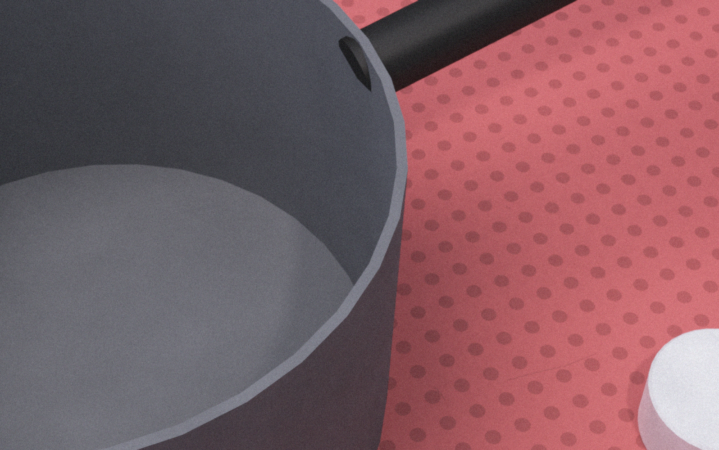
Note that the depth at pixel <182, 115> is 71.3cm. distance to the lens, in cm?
The scene depth at pixel <182, 115> is 71.3 cm.
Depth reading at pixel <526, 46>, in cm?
The z-distance from the camera to pixel <526, 46> is 81 cm.
